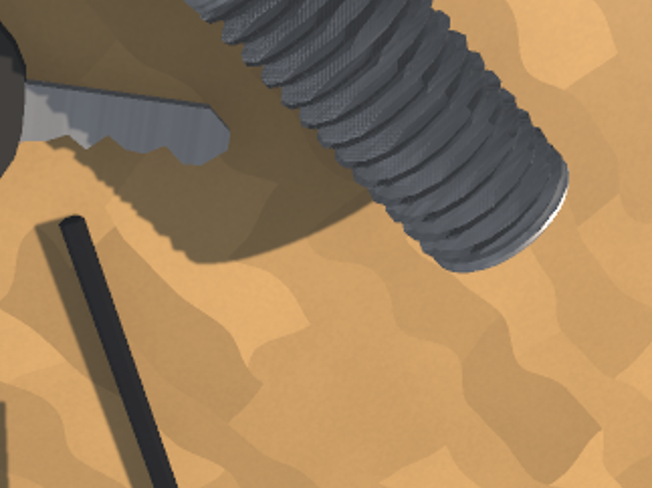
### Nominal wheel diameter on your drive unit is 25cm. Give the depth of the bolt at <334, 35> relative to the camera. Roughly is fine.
9cm

